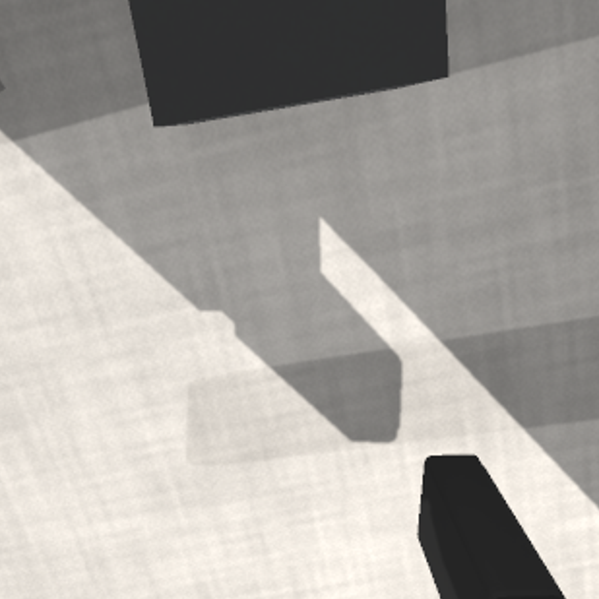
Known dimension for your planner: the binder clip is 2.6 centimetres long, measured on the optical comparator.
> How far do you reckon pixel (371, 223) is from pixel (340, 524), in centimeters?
6.4 centimetres
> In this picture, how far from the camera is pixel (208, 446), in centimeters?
13.1 centimetres
